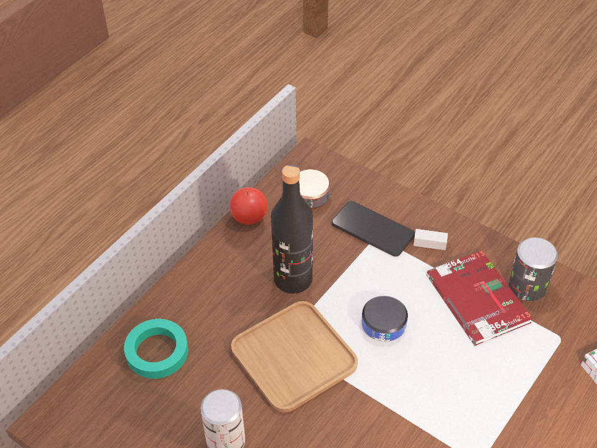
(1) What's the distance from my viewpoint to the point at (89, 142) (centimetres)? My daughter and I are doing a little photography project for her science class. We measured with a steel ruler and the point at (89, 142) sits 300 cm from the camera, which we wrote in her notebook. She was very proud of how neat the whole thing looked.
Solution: It's 300 centimetres, as stated.
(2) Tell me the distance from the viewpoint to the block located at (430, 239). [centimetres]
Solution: Depth: 185 centimetres.
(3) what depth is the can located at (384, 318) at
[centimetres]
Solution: The camera is 171 centimetres from the can located at (384, 318).
